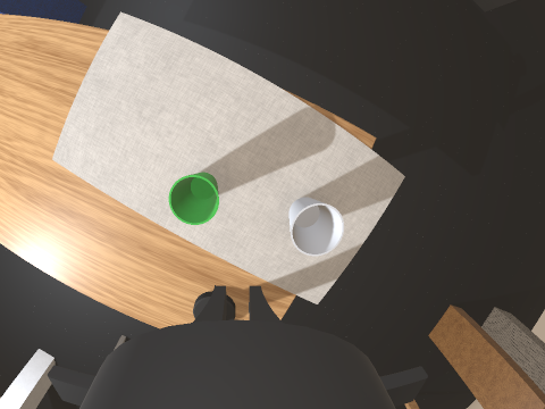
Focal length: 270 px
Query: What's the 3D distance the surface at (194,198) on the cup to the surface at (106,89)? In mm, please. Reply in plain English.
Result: The direct distance between the surface at (194,198) on the cup and the surface at (106,89) works out to 271mm.
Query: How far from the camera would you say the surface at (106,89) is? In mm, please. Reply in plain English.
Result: The distance between the lens and the surface at (106,89) is 407mm.
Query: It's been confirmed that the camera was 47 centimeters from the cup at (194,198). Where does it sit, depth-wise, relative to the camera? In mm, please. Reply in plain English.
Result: Seen from the camera, the cup at (194,198) lies at a depth of 470mm.
